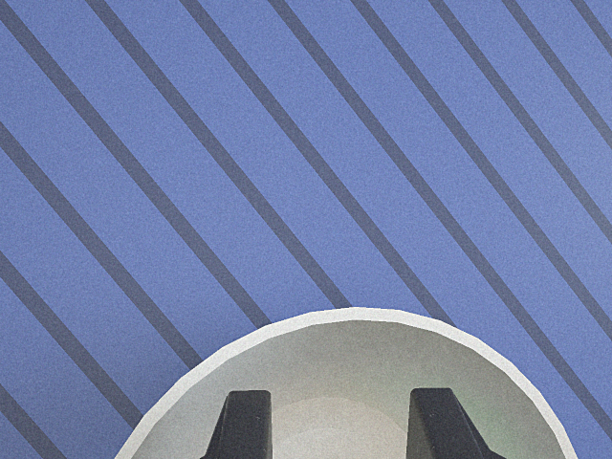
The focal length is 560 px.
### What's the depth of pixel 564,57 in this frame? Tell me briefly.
Close to 19.5 cm.

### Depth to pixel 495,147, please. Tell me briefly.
Looks like 18.8 cm.

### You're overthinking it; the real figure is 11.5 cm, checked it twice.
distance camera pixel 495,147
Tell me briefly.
That's 11.5 cm.

